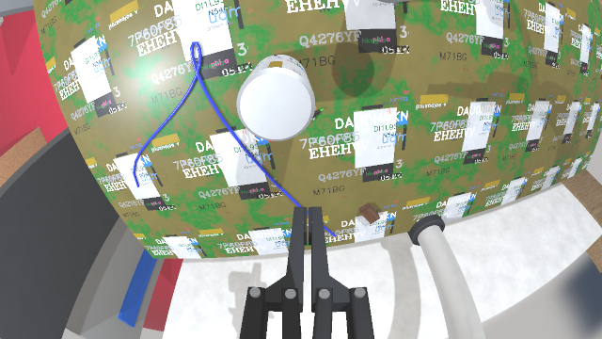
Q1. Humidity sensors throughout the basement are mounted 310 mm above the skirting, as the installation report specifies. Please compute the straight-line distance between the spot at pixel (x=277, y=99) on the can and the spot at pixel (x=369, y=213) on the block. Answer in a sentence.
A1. The 3D distance between the spot at pixel (x=277, y=99) on the can and the spot at pixel (x=369, y=213) on the block comes to 308 mm.

